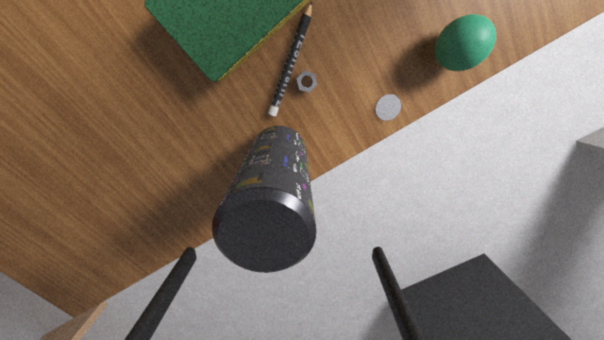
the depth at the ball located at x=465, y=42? Around 17.2cm
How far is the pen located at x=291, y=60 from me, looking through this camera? Around 20.1cm
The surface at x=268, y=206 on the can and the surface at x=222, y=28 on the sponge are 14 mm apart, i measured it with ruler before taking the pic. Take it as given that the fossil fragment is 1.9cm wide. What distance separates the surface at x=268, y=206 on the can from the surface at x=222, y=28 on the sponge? It looks closer to 13.8cm, so I'd double-check that 14 mm.
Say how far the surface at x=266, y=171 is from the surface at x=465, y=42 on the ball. Around 17.2cm
